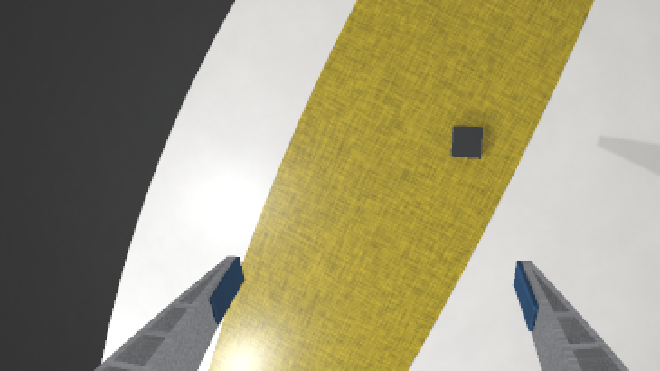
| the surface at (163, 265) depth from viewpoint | 49 cm |
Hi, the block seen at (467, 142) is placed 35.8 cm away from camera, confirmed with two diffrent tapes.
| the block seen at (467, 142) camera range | 35.8 cm |
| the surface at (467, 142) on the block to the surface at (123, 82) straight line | 127.4 cm |
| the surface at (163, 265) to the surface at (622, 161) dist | 49.6 cm |
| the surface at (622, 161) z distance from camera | 33.5 cm |
